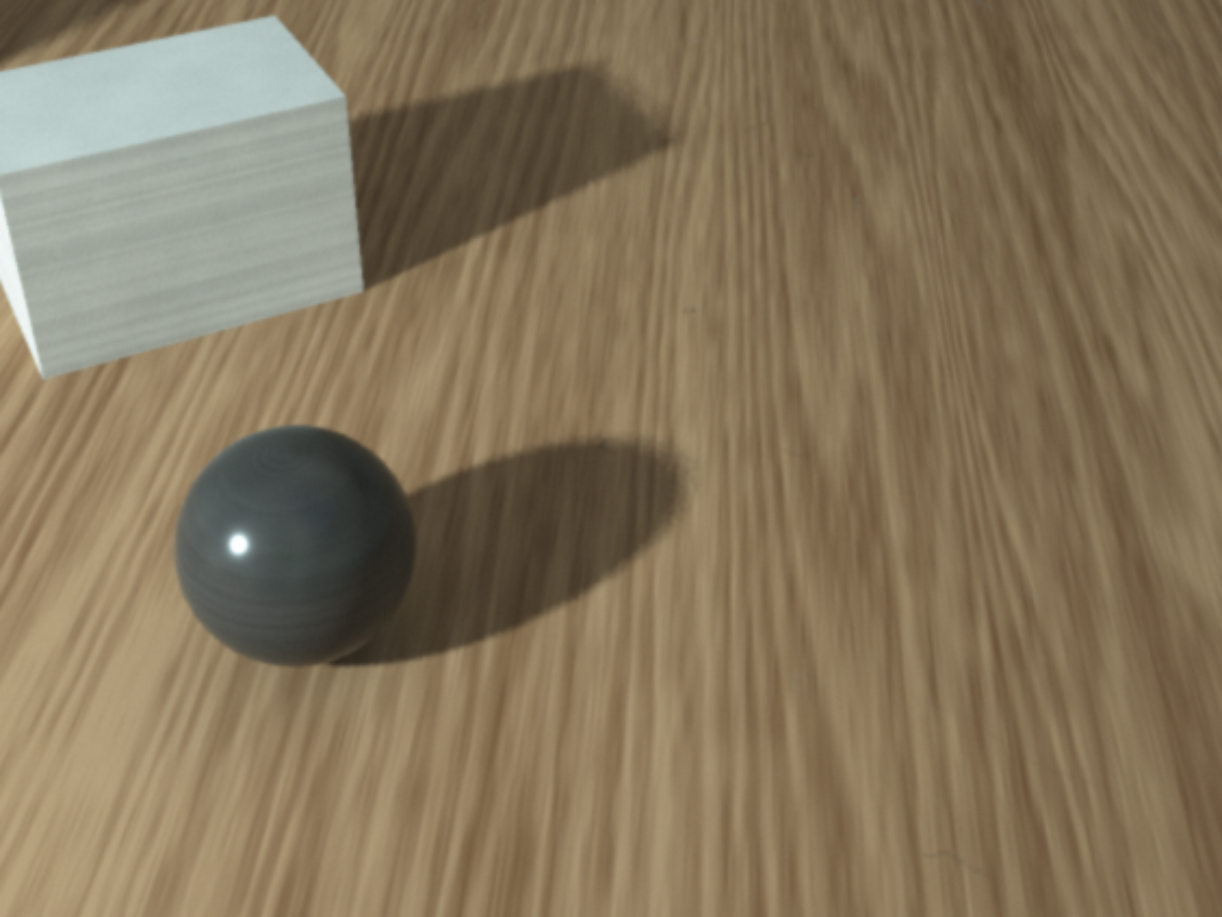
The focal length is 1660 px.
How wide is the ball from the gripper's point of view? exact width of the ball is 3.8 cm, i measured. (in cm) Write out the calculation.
Actual size ≈ 3.8 cm (as stated)
No estimate is needed, so the answer is 3.8 cm.
